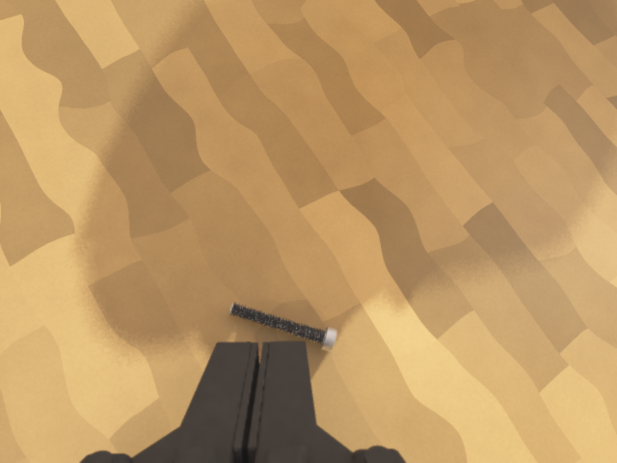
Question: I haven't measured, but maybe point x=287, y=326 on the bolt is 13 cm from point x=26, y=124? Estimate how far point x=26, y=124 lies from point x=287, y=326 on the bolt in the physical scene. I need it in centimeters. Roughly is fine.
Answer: About 10 cm

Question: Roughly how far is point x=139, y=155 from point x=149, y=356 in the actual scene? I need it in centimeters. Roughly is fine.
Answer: About 6 cm

